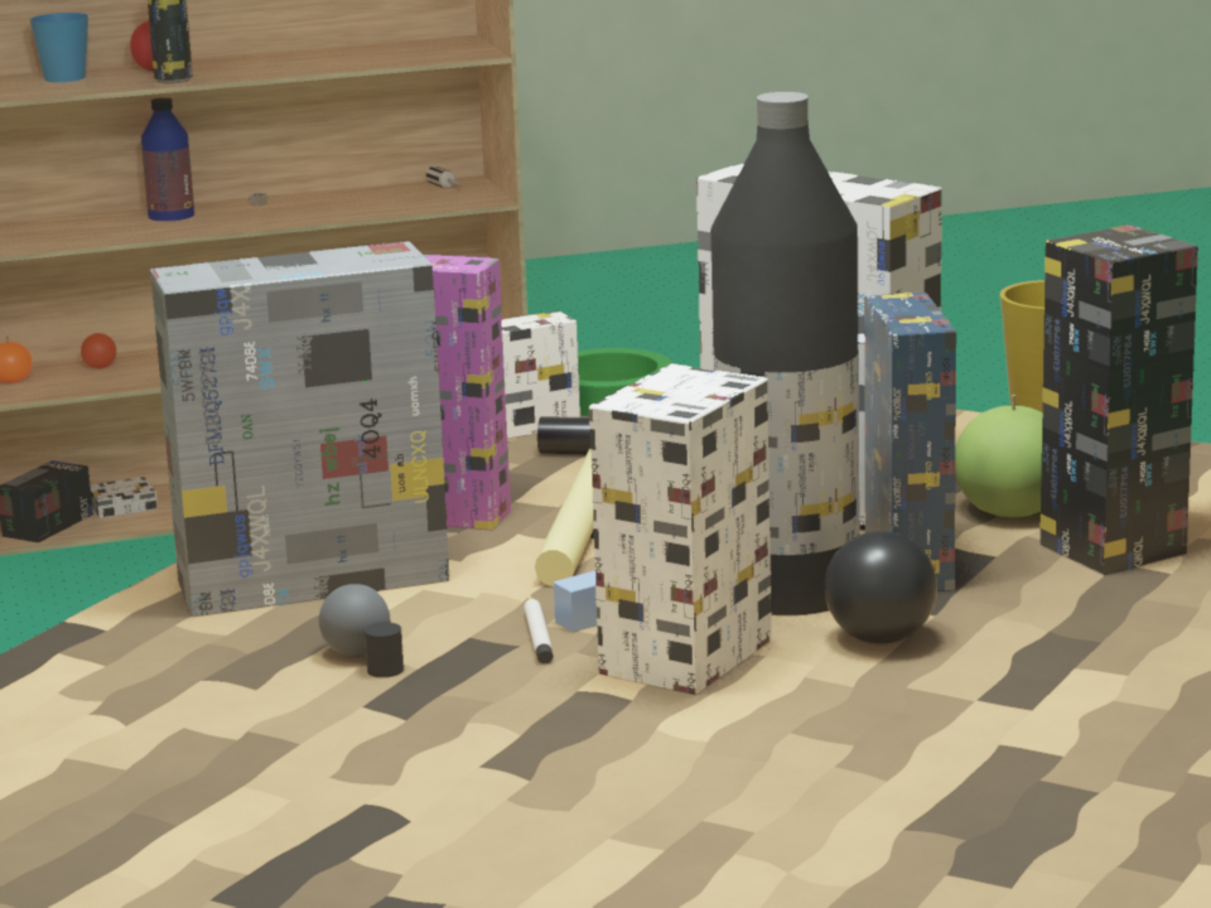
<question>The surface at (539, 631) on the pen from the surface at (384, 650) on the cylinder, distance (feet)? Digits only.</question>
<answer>0.3</answer>
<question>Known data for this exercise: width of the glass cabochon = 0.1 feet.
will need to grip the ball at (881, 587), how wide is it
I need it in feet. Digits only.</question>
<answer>0.2</answer>
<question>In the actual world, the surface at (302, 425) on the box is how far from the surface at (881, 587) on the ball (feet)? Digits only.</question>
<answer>1.2</answer>
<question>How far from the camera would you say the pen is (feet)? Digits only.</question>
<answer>5.4</answer>
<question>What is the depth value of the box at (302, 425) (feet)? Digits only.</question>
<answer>5.5</answer>
